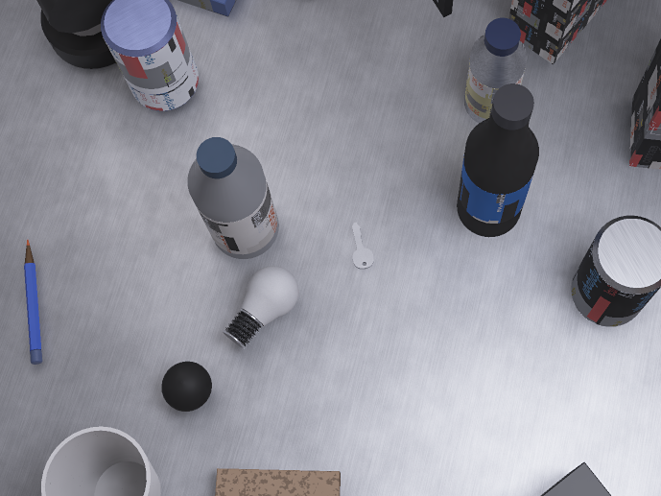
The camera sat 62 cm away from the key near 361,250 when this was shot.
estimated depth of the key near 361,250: 62 cm.
